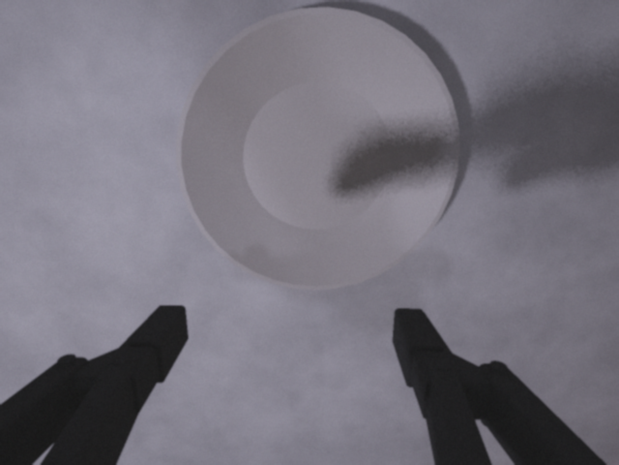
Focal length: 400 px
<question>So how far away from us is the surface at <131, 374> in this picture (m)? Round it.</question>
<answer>0.11</answer>
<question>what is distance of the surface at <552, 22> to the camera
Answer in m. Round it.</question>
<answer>0.23</answer>
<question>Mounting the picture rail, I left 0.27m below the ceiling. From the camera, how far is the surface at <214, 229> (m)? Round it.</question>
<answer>0.25</answer>
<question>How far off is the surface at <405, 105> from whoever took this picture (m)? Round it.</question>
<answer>0.23</answer>
